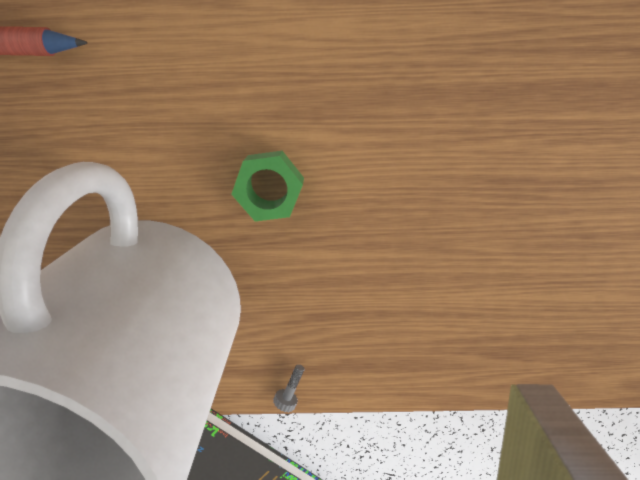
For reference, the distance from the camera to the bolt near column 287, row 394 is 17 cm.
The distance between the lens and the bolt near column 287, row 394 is 17 cm.
